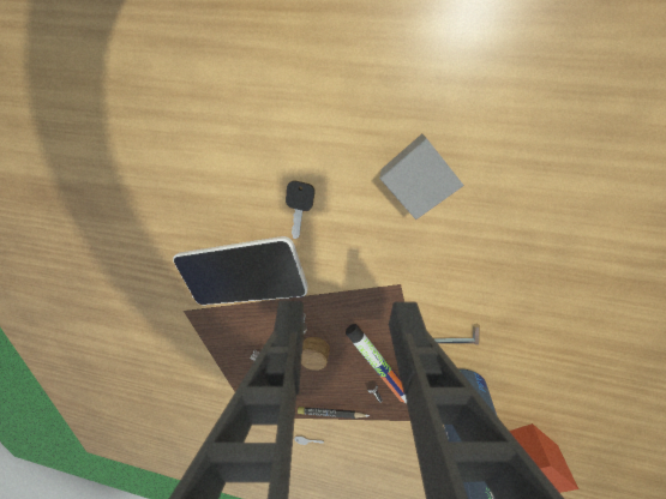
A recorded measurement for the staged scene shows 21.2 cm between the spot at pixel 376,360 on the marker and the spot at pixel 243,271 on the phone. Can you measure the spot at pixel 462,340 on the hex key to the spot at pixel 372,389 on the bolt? 15 cm
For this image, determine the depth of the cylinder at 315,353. 37.7 cm
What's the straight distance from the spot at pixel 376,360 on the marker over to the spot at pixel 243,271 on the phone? 21.2 cm
